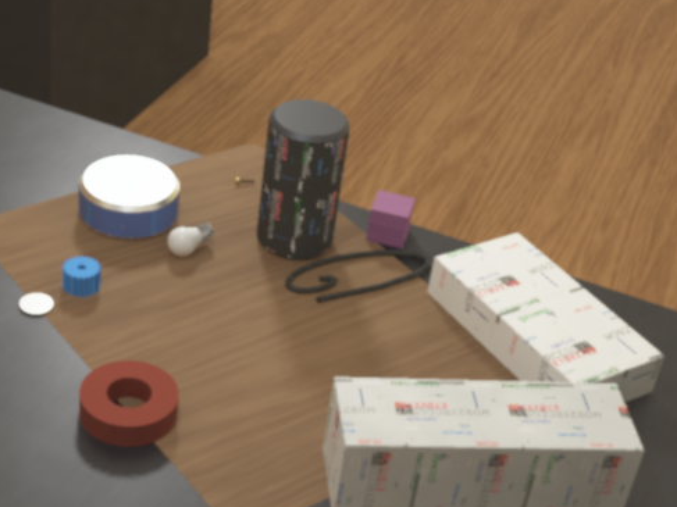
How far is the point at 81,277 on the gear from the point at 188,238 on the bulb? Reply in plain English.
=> approx 0.102 m
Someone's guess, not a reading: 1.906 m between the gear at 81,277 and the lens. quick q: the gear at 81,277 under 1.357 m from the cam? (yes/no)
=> yes
